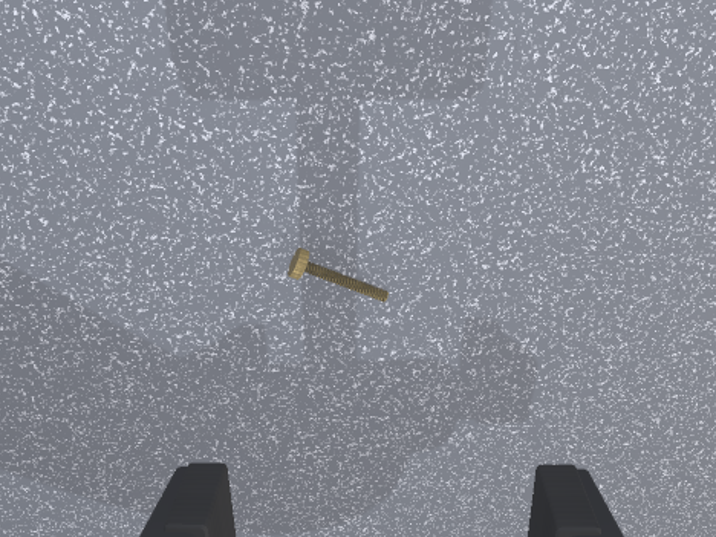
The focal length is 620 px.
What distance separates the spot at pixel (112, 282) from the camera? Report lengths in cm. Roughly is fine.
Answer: About 20 cm.
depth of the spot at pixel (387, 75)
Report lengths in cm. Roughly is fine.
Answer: About 17 cm.
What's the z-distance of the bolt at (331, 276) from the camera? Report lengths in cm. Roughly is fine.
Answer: About 19 cm.
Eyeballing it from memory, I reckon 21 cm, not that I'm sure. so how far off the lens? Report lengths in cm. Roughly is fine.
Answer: About 19 cm.
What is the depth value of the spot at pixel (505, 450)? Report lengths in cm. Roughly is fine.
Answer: About 26 cm.
